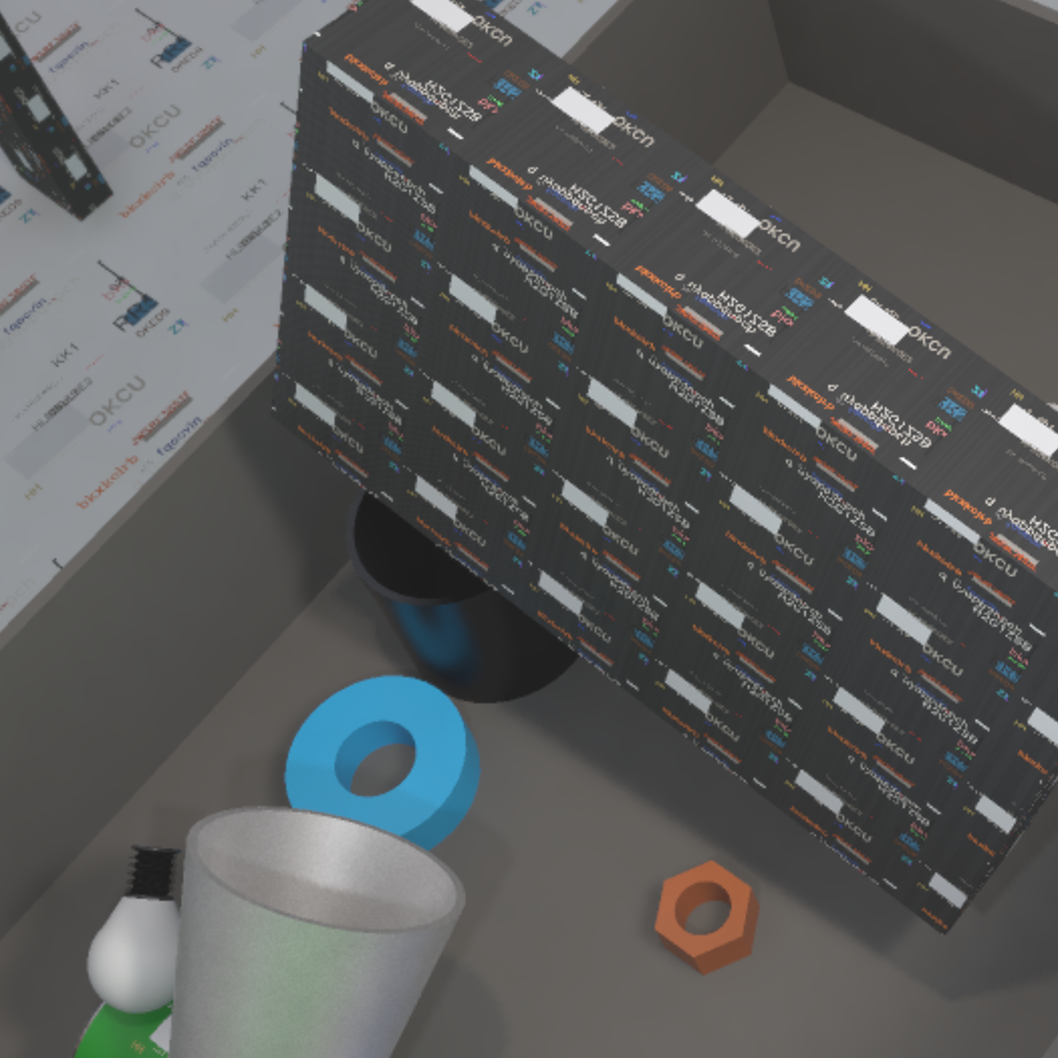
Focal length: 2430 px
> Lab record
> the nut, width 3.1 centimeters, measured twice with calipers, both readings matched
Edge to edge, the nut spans 3.1 centimeters.
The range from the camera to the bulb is 68.1 centimeters.
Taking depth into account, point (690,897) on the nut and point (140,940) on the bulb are 16.5 centimeters apart.
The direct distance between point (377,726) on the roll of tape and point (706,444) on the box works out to 24.5 centimeters.
